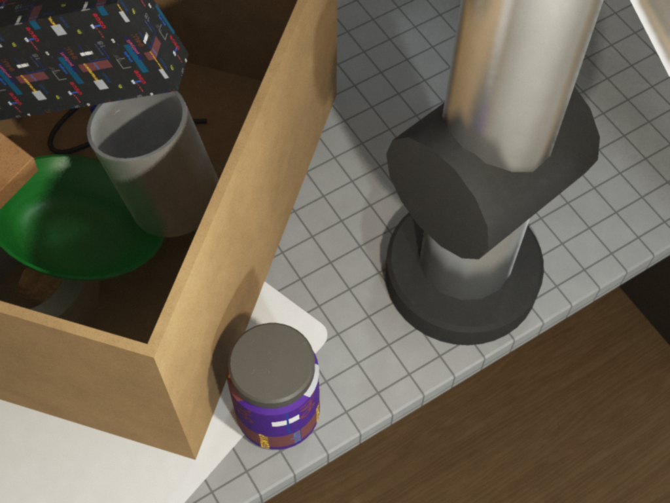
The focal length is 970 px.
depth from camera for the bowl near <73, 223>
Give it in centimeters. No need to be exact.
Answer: Its depth is about 86 cm.
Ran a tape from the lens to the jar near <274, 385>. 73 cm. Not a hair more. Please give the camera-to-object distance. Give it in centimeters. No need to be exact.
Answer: Depth: 73 cm.
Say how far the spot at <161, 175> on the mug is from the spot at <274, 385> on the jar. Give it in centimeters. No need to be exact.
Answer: Straight line: 19 cm.
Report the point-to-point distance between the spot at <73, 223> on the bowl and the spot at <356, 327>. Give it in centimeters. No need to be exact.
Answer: 27 cm
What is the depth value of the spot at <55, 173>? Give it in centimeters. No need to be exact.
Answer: 88 cm.
